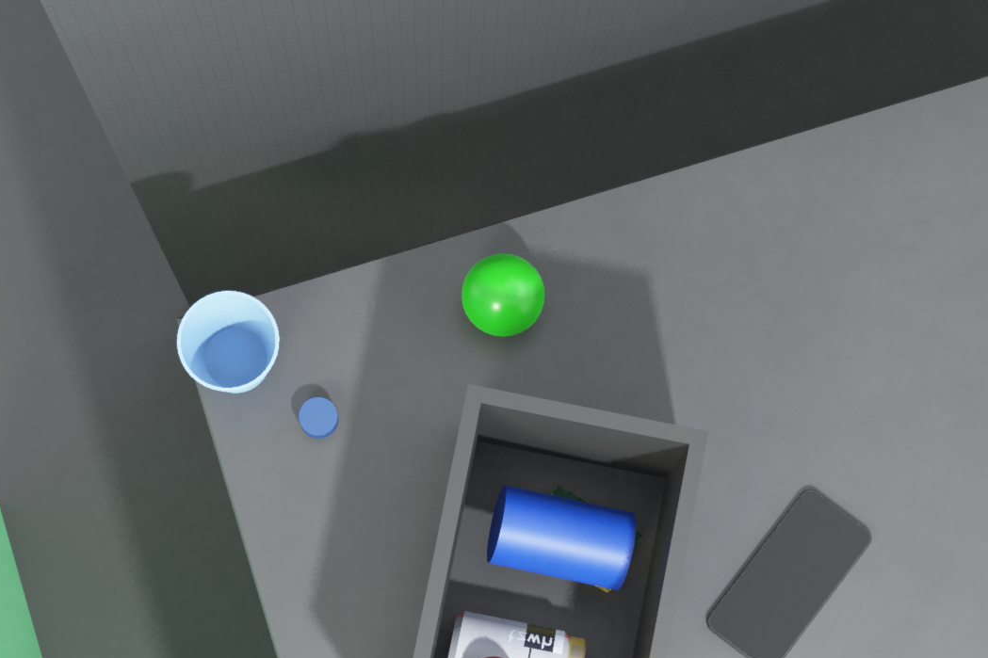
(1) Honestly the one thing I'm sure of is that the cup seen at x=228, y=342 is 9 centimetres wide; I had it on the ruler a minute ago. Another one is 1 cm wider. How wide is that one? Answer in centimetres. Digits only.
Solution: 10
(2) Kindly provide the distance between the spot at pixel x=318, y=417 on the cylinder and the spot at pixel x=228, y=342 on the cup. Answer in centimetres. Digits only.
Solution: 11
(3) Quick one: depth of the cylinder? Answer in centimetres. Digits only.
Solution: 231
